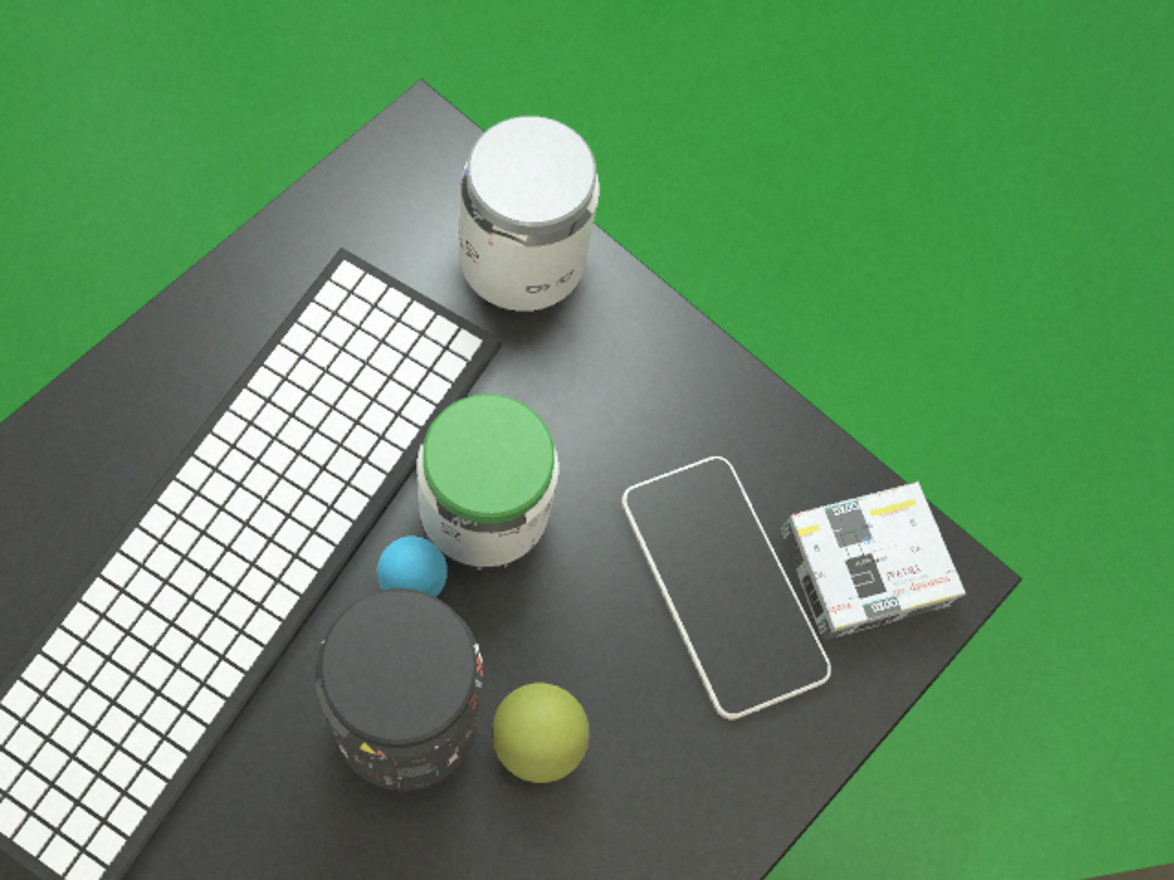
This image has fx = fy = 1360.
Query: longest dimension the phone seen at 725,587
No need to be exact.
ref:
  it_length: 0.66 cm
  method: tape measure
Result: It looks closer to 16 cm, so I'd double-check that 0.66 cm.
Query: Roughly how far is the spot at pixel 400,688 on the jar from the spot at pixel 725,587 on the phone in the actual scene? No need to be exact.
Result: 26 cm
